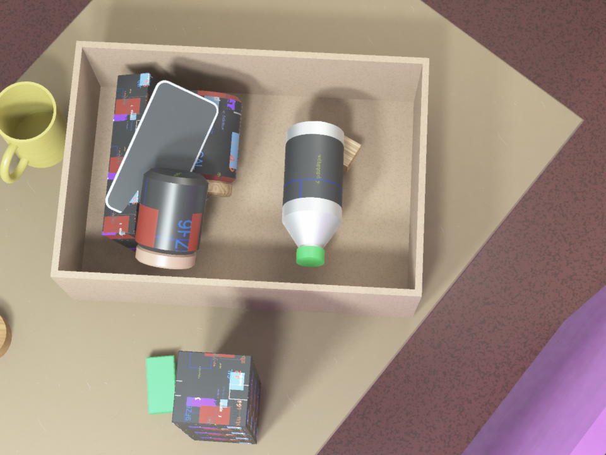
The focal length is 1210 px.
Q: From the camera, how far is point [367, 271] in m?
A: 1.36 m or so.
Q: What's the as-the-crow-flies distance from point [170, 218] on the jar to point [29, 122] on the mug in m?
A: approx 0.28 m
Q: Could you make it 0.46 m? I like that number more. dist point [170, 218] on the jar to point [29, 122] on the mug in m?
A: 0.28 m
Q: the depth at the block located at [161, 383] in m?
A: Depth: 1.31 m.
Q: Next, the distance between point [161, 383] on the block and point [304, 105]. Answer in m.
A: It's about 0.36 m.
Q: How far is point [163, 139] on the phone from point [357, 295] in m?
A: They're about 0.26 m apart.
